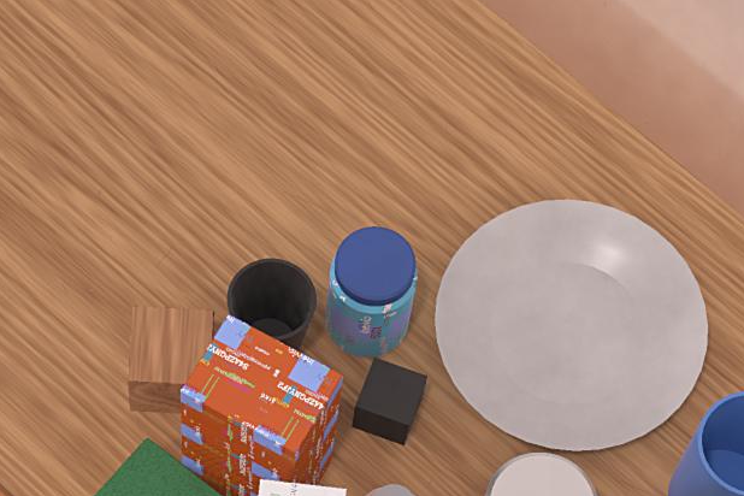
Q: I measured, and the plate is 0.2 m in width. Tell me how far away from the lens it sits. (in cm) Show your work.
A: Actual size = 20.0 cm (your figure)
Endpoints: (440, 290), (703, 360)
Size in pixels = √((703 − 440)² + (360 − 290)²) = 272 px
Focal length ≈ 2370 px
Distance from the camera = focal length × actual size / size in pixels = 2370 × 20.0 / 272 = 174.3 cm
